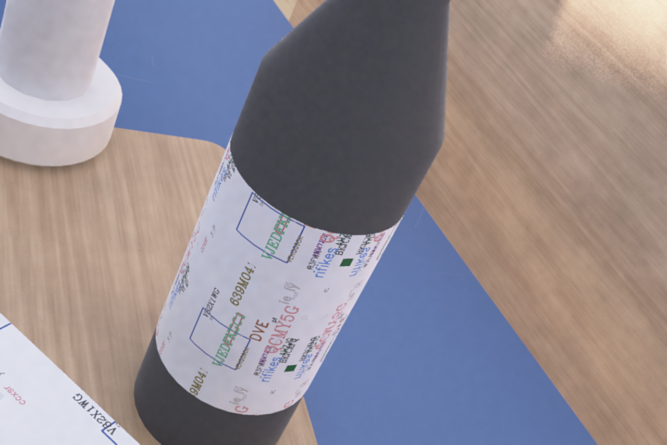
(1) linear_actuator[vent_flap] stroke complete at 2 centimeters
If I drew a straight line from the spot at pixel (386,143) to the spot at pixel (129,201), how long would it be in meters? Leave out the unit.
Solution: 0.263
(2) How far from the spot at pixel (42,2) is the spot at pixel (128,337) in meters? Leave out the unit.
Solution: 0.18
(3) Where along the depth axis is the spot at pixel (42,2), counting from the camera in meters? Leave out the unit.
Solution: 0.534
